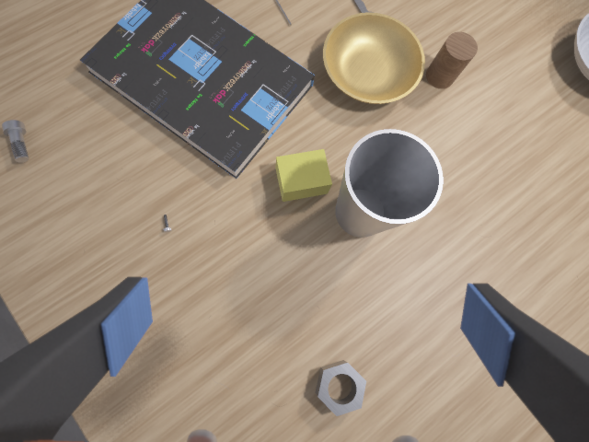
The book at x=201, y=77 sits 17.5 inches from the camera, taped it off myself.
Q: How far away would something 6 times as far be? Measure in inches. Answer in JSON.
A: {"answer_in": 105}
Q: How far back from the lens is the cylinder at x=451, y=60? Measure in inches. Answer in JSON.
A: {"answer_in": 17.3}
